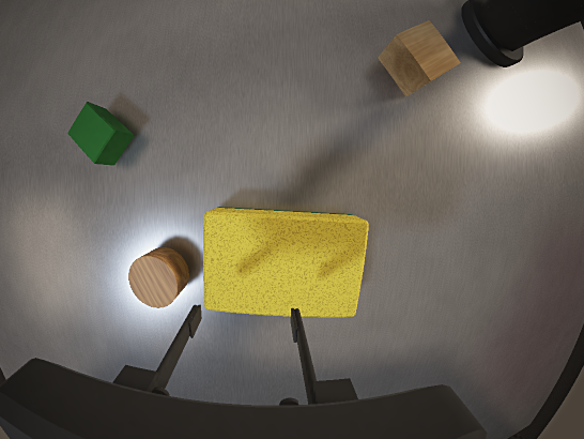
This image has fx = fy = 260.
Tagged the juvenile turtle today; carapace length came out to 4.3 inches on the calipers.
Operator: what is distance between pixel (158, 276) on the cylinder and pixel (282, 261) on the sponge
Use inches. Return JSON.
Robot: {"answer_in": 3.7}
